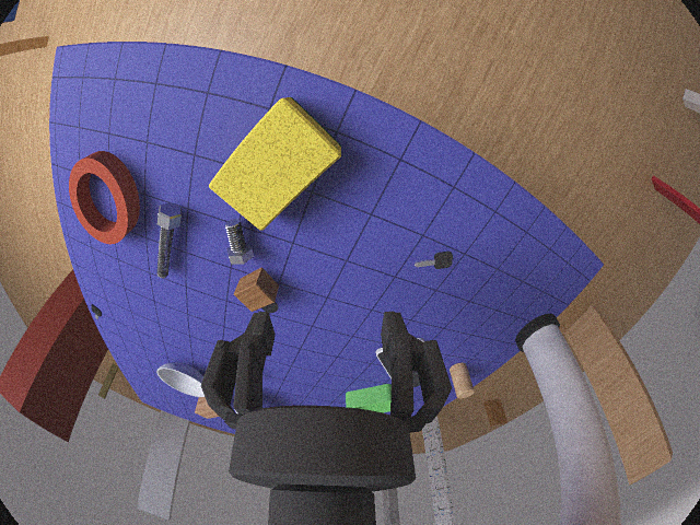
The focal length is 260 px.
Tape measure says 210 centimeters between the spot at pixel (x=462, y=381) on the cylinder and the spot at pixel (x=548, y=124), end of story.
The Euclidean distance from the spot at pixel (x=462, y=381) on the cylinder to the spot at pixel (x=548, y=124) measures 210 centimeters.
